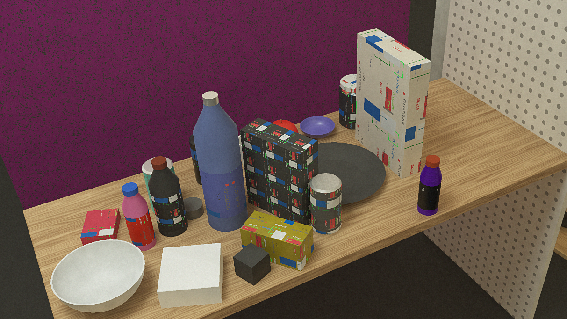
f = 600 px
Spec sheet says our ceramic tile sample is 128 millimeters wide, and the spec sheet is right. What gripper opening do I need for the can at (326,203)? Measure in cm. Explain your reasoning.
Depth ~ 124.9 cm
Edge pixels: (310, 203), (341, 203)
Apparent size = 341 - 310 = 31 px
True size = depth * apparent size / focal length = 124.9 * 31 / 600 = 6.5 cm
